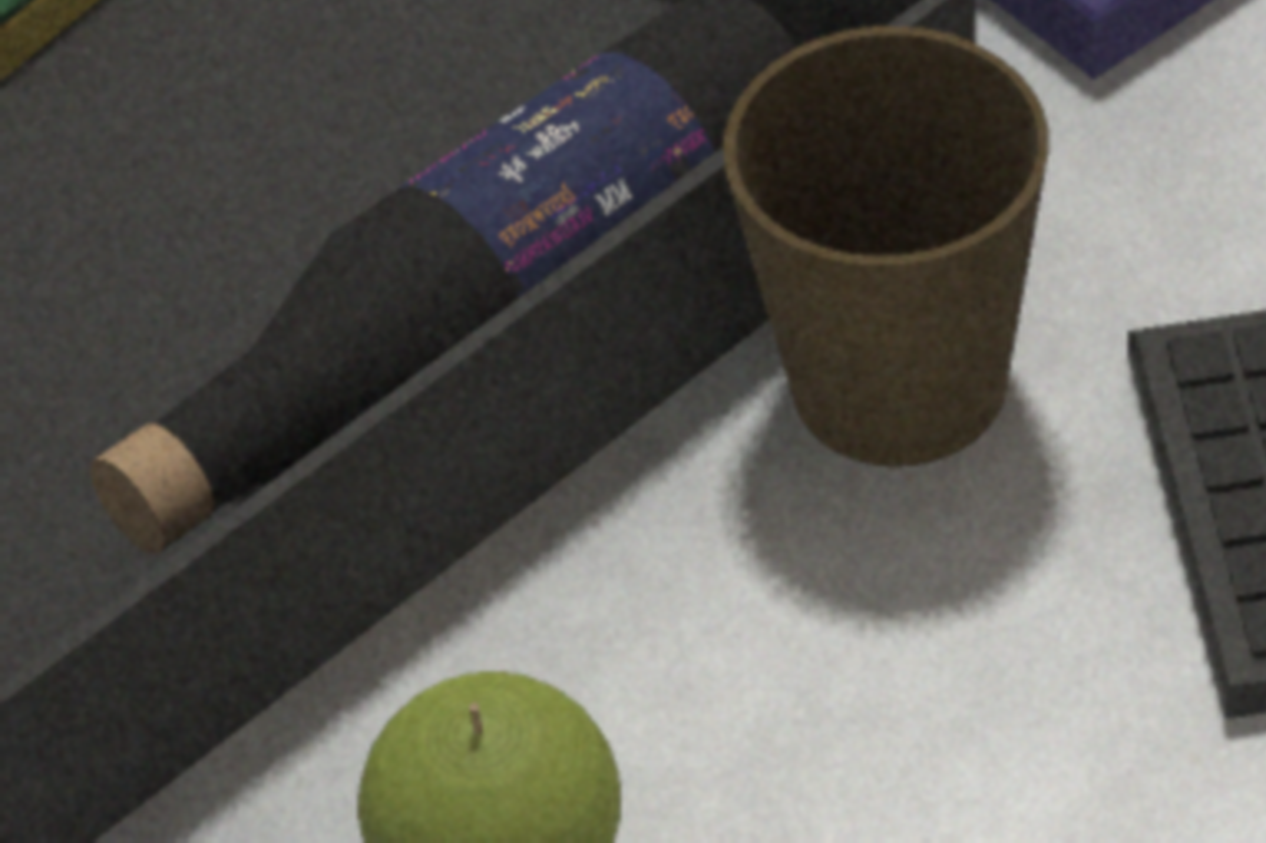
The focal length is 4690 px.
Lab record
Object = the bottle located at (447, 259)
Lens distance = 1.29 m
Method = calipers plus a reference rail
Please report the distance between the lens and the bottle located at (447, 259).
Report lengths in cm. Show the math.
Depth = 129.0 cm (given)
No estimate is needed, so the answer is 129.0 cm.
